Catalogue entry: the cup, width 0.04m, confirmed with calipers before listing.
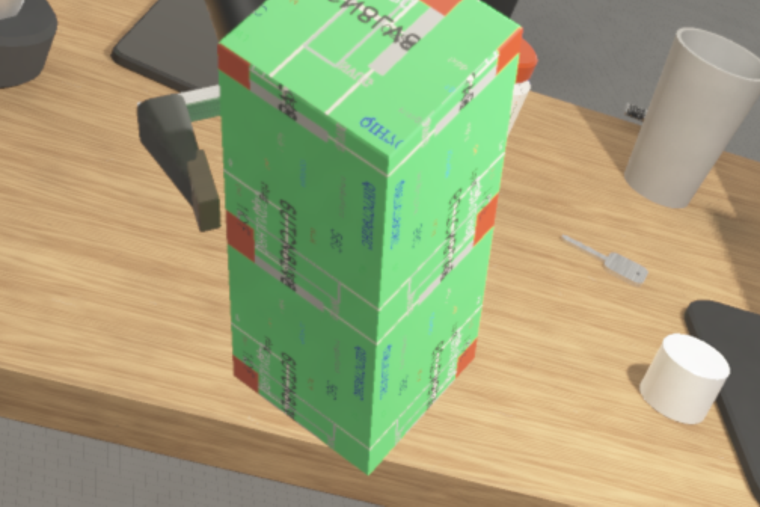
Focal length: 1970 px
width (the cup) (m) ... 0.04
